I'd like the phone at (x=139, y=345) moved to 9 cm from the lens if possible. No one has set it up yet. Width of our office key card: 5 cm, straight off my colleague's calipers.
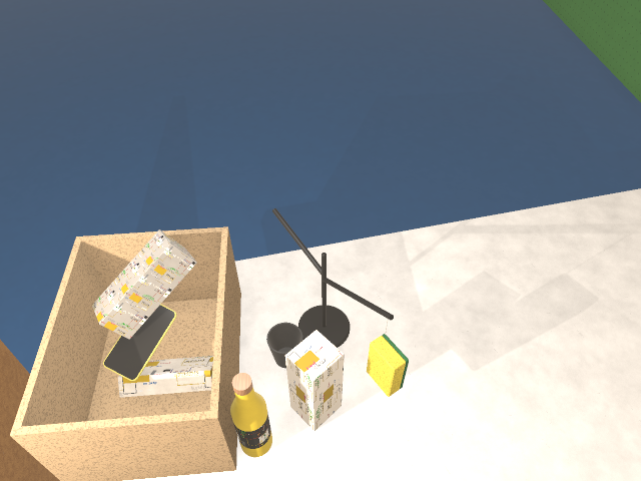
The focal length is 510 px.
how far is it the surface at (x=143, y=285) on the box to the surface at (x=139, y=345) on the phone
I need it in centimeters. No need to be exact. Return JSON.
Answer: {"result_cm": 12}
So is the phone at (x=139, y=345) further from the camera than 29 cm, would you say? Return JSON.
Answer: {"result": true}
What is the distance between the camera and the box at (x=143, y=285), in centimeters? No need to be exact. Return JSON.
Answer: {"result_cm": 92}
